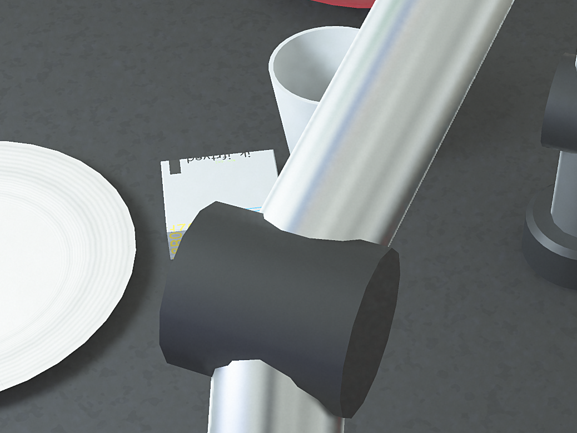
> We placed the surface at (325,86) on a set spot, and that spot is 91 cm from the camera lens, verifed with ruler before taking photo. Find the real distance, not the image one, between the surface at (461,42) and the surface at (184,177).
44.9 cm.
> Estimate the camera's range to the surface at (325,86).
91 cm.
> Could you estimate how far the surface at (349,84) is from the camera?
42.7 cm.
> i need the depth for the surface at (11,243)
85.2 cm.
